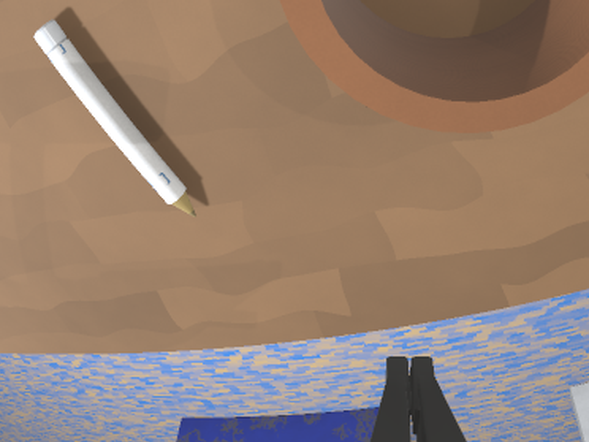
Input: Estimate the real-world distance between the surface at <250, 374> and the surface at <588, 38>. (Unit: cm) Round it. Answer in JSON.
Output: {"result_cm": 153}
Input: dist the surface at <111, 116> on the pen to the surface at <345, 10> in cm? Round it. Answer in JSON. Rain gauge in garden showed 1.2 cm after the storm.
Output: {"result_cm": 10}
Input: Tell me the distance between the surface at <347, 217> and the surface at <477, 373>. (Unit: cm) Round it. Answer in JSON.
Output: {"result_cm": 139}
